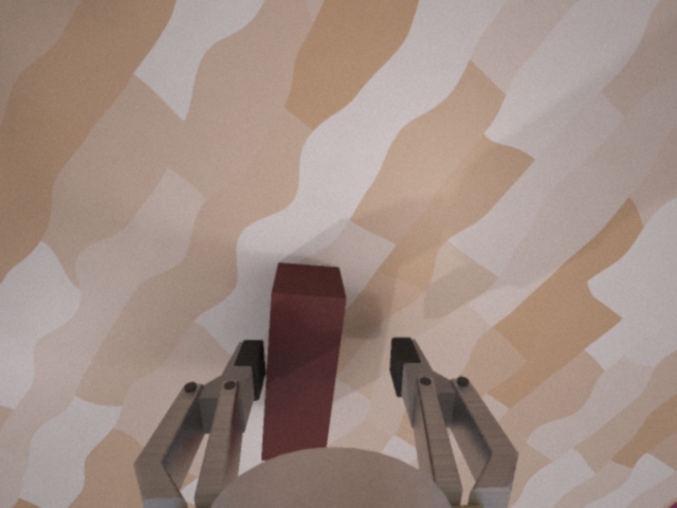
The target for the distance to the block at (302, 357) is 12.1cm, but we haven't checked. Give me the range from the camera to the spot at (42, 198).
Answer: 16.6cm.
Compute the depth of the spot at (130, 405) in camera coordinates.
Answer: Looks like 20.6cm.
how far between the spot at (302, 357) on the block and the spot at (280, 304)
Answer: Somewhere around 2.8cm.
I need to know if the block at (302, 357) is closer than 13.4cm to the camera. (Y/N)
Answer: N
